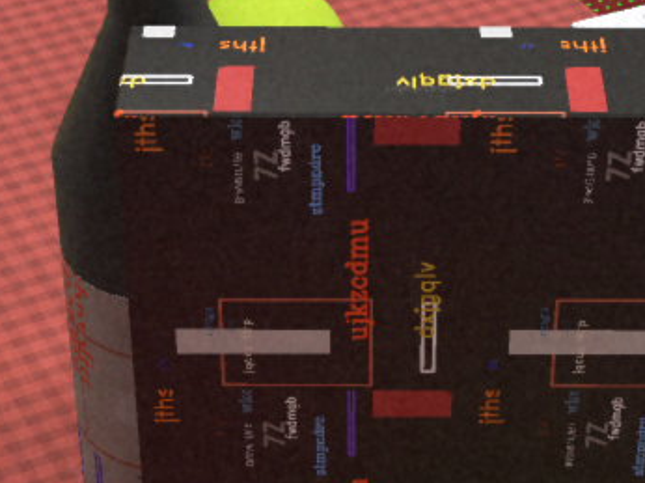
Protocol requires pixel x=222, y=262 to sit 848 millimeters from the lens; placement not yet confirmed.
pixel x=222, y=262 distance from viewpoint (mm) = 605
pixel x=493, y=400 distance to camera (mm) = 633
